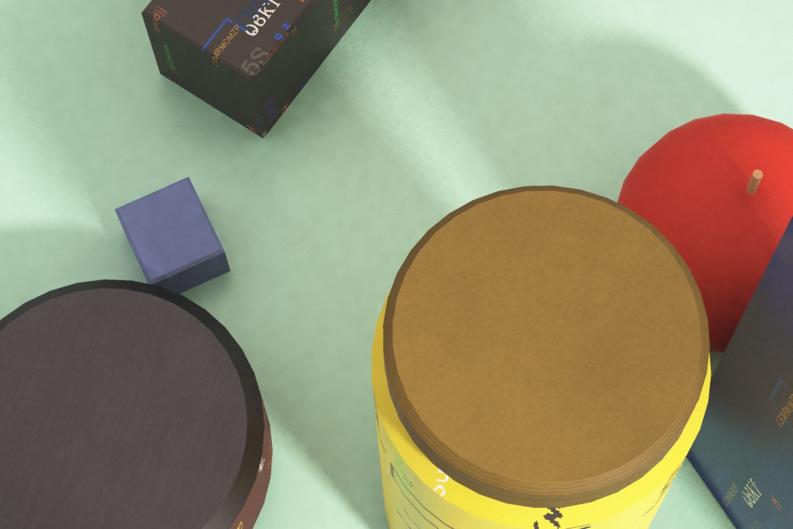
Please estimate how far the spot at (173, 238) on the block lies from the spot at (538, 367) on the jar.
Approximately 0.175 m.
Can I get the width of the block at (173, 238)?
Somewhere near 0.023 m.
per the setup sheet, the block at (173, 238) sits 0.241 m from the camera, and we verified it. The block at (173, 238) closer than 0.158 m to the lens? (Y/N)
N
